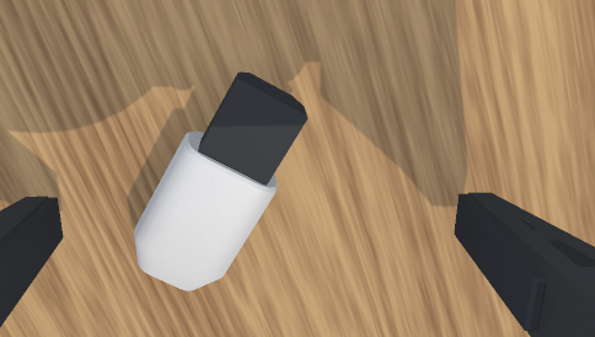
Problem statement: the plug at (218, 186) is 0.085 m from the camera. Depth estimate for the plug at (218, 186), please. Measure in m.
0.085 m
